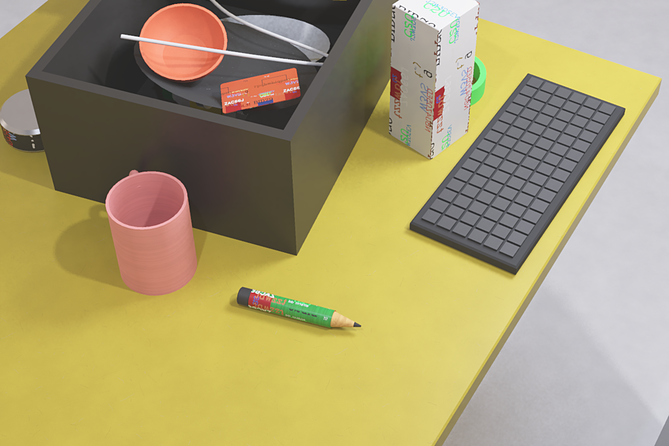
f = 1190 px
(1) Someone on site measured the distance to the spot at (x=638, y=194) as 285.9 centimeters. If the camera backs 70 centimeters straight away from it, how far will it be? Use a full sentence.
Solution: That comes to 355.9 centimeters.
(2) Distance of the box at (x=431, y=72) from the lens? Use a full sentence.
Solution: The distance between the lens and the box at (x=431, y=72) is 153.3 centimeters.
